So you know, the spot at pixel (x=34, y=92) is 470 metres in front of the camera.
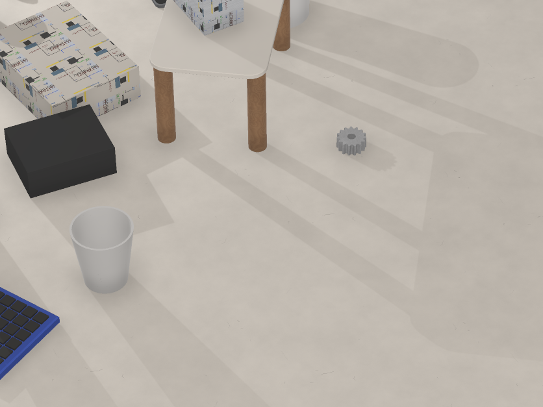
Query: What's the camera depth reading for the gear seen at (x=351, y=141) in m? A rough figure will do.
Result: 3.1 metres
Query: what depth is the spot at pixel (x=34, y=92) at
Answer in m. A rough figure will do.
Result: That 470 metres doesn't fit this picture. I'd estimate 3.1 metres.
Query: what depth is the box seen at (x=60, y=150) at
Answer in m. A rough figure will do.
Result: 3 metres
